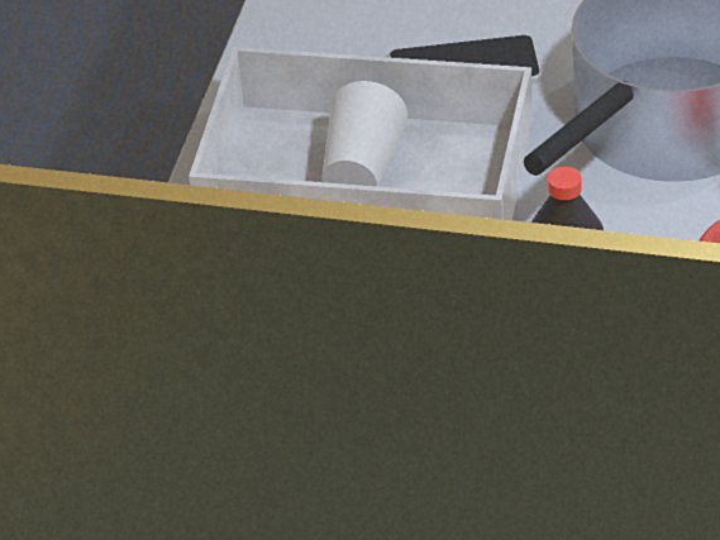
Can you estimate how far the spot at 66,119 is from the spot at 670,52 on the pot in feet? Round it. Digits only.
4
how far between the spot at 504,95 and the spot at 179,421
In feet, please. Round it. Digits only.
2
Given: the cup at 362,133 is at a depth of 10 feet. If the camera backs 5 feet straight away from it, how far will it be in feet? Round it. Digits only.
15
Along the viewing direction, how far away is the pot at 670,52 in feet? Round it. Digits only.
11
